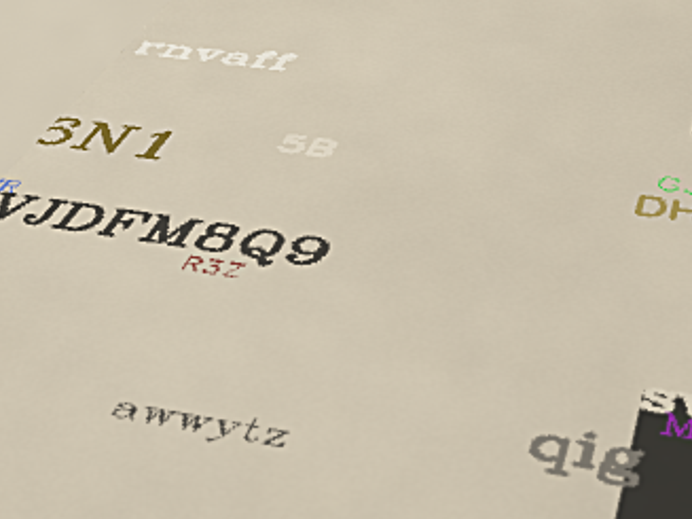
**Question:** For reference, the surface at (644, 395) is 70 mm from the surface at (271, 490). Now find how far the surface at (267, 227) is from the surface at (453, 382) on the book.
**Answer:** I get 65 mm.

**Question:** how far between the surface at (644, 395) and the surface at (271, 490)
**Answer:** The answer is 70 mm.

